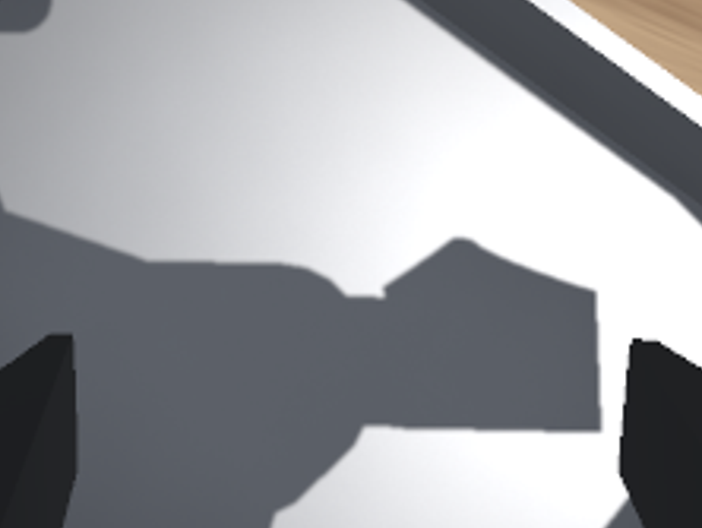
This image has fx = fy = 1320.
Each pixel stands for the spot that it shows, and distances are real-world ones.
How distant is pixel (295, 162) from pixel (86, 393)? 5.2cm
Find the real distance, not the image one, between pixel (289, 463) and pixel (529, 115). 7cm
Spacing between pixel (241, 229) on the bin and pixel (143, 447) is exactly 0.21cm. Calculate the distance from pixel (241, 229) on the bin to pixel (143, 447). It looks closer to 4cm, so I'd double-check that 0.21cm.
